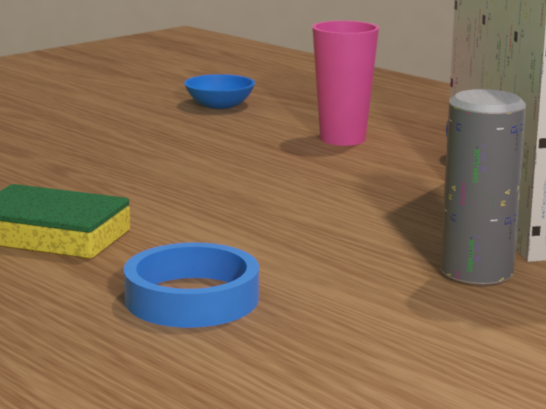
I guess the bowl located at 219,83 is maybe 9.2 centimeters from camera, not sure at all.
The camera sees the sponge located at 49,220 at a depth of 91.3 centimeters.
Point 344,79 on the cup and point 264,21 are 279.9 centimeters apart.
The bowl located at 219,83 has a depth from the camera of 137 centimeters.
